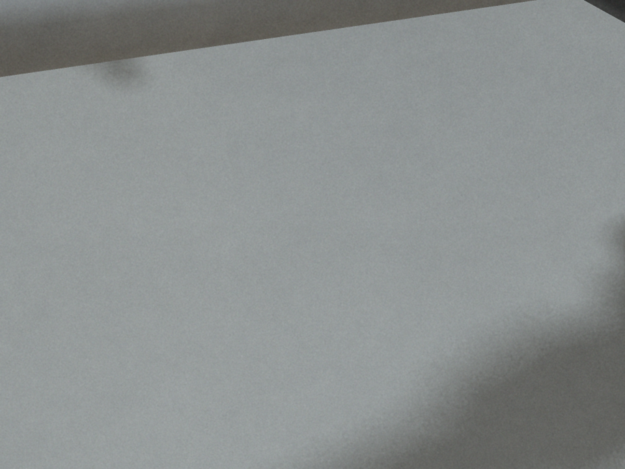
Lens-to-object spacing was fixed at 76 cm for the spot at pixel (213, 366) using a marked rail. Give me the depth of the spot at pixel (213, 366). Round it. 76 cm
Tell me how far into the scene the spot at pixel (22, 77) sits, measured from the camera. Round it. ~91 cm
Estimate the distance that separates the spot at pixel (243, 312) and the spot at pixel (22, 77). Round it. ~18 cm
